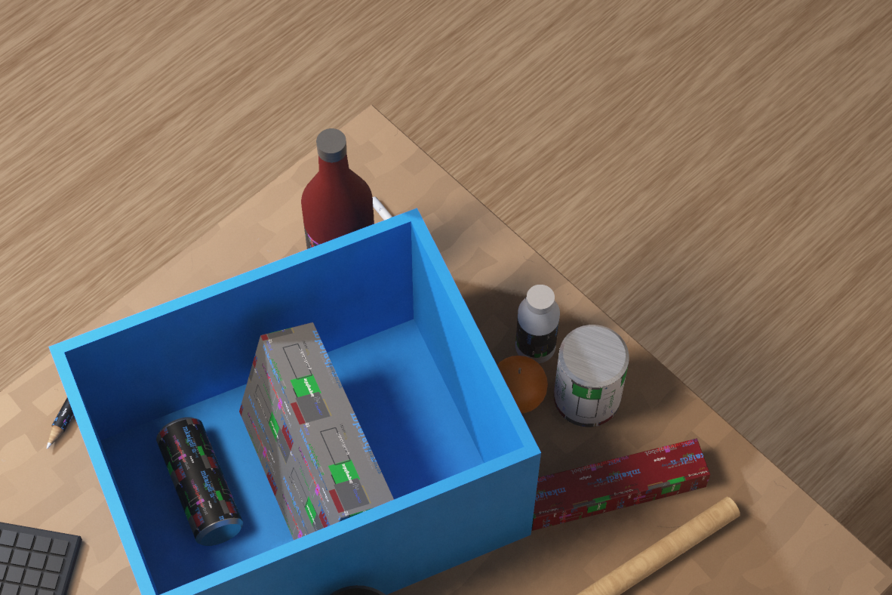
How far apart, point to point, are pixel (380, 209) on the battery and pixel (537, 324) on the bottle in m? 0.27
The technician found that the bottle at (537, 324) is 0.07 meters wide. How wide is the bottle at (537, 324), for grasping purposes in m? 0.07
